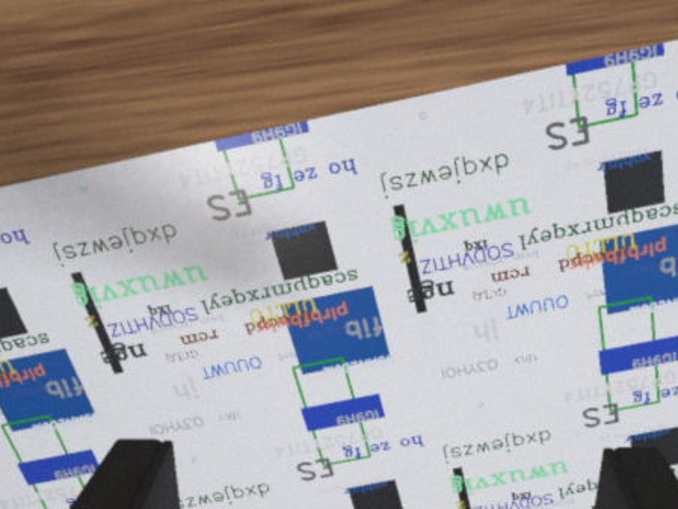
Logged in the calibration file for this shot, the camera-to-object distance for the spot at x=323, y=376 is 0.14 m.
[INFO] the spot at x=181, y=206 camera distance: 0.13 m
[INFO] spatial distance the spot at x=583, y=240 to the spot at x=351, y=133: 0.04 m
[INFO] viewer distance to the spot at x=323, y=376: 0.14 m
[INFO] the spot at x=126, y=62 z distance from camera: 0.12 m
